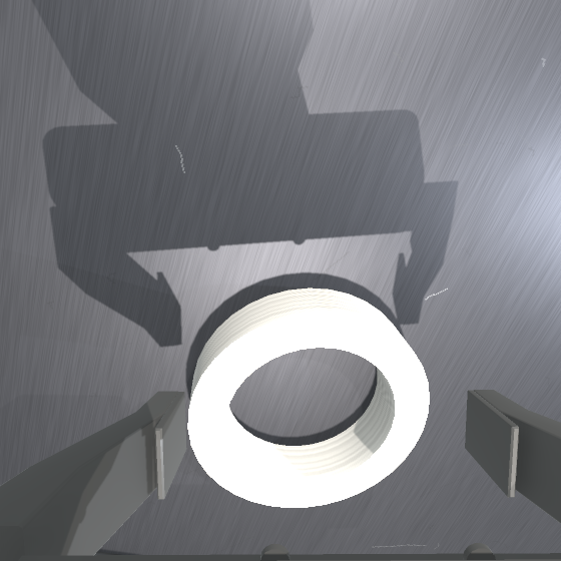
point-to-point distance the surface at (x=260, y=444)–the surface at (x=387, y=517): 10.3 cm
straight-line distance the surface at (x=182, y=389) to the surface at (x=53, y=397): 5.9 cm
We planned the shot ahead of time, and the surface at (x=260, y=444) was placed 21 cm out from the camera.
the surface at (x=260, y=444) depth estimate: 21 cm
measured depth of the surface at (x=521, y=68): 15.7 cm
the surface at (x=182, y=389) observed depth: 19.6 cm
